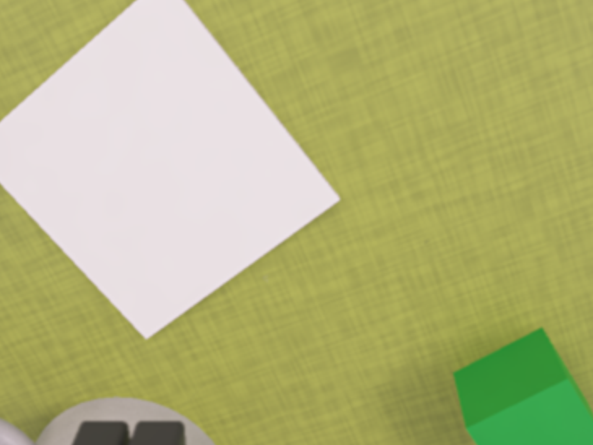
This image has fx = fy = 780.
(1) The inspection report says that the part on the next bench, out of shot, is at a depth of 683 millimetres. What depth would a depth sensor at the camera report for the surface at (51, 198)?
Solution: 265 millimetres
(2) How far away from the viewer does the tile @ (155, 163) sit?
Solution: 259 millimetres
